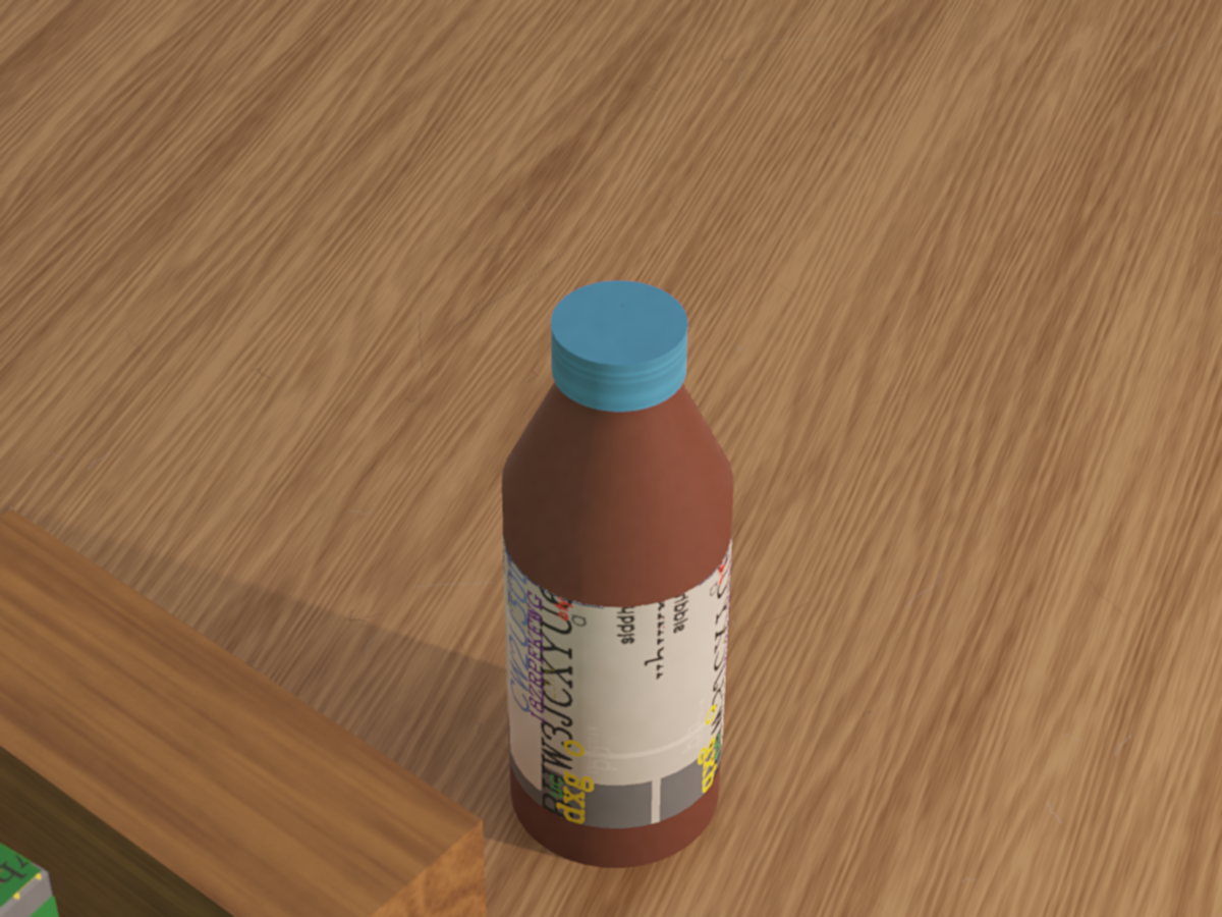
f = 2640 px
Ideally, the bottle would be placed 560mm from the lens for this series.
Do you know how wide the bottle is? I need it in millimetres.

52mm

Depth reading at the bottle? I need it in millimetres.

593mm

